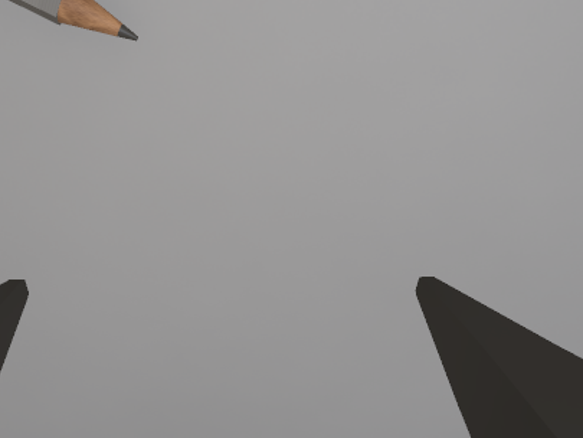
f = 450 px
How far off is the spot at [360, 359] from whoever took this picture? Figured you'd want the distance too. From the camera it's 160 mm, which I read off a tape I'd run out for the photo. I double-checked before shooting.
160 mm

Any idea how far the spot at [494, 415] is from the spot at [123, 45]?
104 mm

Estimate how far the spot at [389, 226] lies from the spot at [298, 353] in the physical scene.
56 mm

